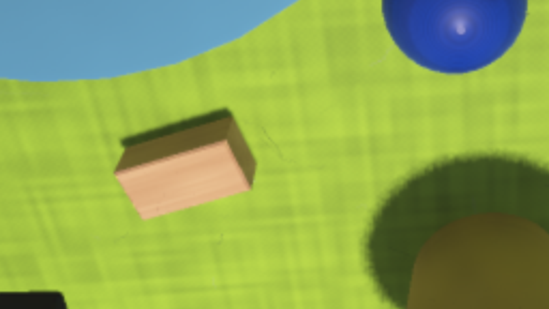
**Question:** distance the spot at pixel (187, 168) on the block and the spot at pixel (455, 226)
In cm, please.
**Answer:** approximately 10 cm

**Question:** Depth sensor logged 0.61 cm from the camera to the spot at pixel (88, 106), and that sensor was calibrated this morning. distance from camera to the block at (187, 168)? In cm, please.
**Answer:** approximately 27.6 cm

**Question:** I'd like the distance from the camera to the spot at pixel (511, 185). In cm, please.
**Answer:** approximately 28.7 cm

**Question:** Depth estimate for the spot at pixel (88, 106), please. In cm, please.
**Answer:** About 28.8 cm, going by the photo. Is 0.61 cm a typo?

